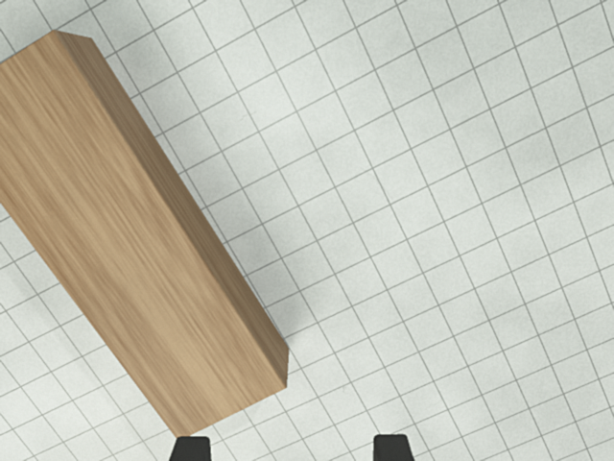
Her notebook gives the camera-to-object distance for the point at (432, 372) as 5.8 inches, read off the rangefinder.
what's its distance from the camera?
5.8 inches.

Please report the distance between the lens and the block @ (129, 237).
~4.5 inches.

